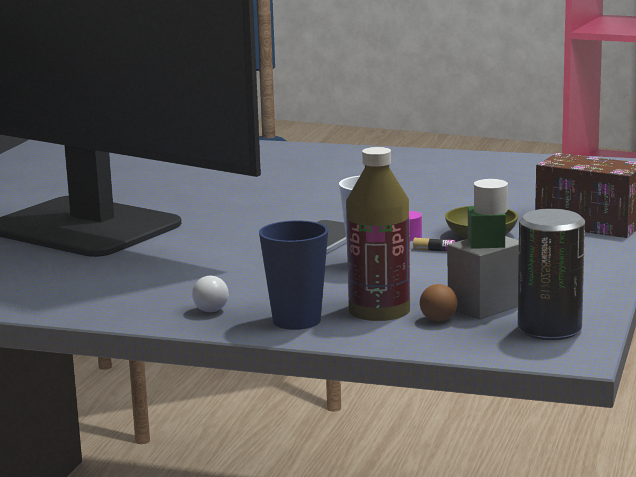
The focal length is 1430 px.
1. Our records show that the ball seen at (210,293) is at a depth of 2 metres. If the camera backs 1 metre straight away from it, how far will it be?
3 metres
